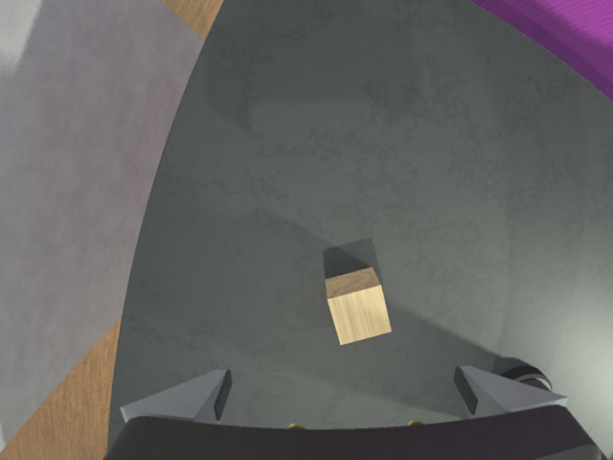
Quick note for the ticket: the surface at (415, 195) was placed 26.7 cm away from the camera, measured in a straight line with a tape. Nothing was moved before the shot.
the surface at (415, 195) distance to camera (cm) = 26.7
